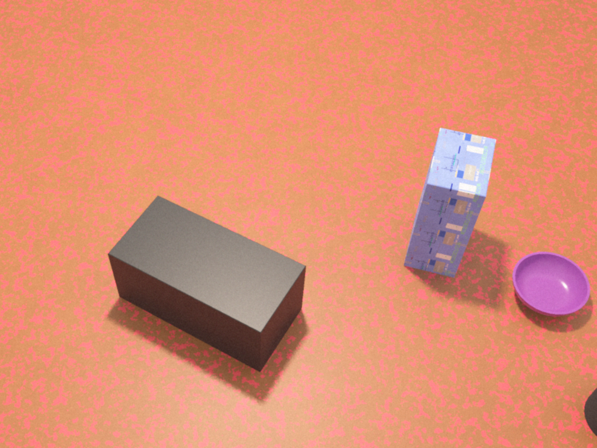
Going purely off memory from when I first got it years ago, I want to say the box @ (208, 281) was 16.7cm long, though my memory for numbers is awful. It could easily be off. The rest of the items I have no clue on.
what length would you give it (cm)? It measures roughly 22.8 centimeters.
